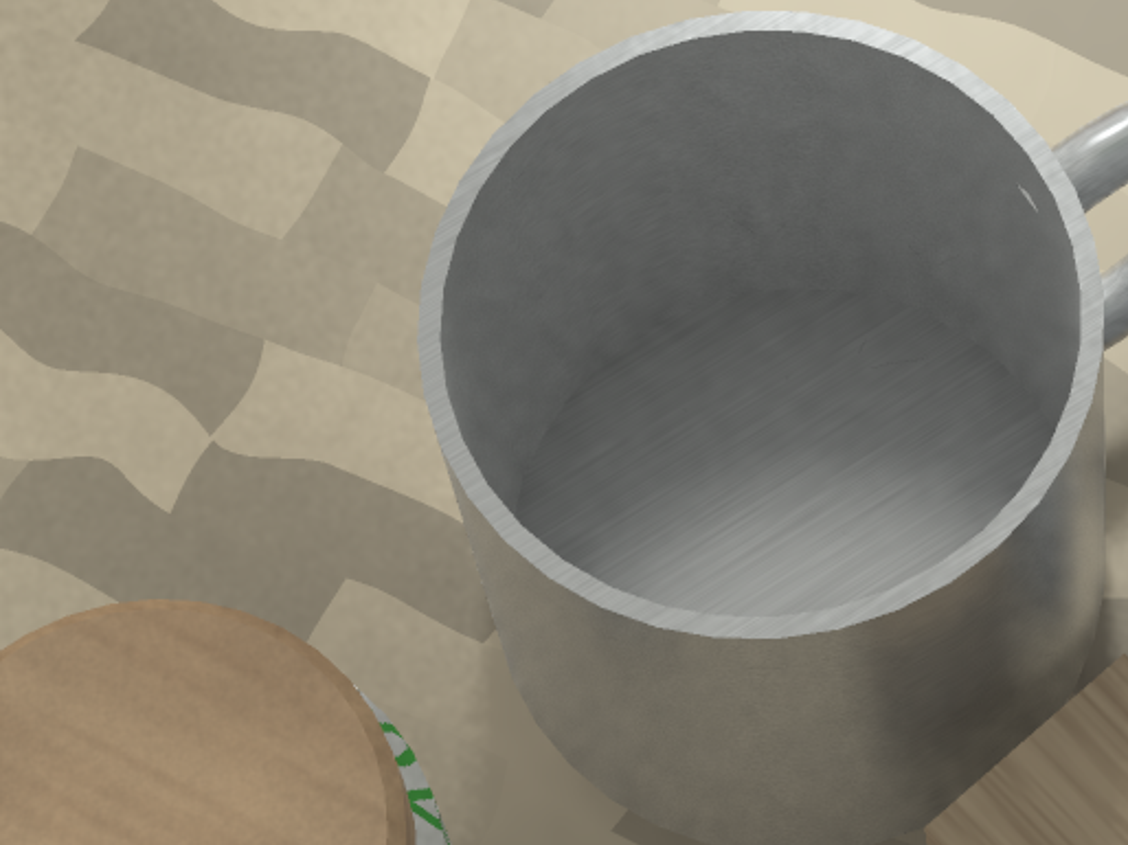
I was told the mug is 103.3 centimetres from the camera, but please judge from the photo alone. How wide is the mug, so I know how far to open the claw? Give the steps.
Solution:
Depth ≈ 69.6 cm
Edges: (424, 385), (1103, 474)
Span in the image = √((1103 − 424)² + (474 − 385)²) = 685 px
Focal length ≈ 5240 px
Actual span = depth × span in the image ÷ focal length = 69.6 × 685 ÷ 5240 = 9.1 cm
